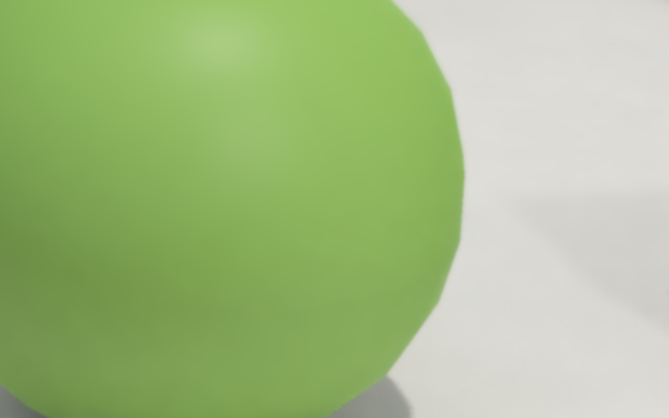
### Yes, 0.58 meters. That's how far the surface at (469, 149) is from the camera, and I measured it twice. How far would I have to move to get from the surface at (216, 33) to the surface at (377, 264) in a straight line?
0.043 meters

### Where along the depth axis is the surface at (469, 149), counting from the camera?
0.58 meters

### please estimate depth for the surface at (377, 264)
0.383 meters

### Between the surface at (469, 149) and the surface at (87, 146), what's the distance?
0.22 meters

